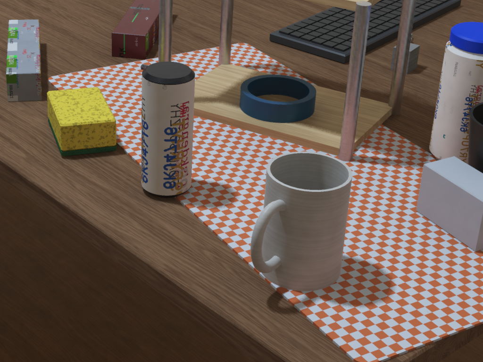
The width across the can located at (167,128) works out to 52 mm.
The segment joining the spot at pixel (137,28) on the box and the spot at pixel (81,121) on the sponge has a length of 326 mm.
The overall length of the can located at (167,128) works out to 140 mm.
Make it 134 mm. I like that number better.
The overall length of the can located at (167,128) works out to 140 mm.
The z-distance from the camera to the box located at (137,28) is 1372 mm.
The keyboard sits 1472 mm from the camera.
